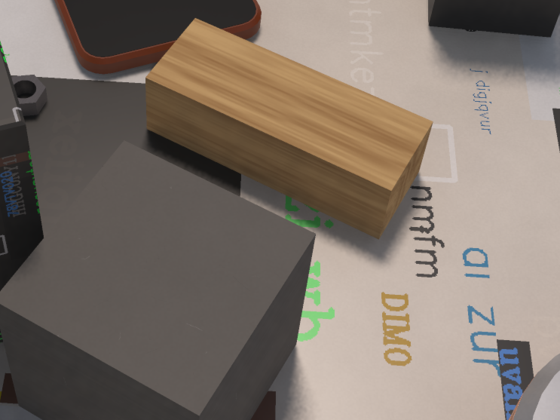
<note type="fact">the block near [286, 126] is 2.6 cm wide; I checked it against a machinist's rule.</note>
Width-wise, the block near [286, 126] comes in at 2.6 cm.
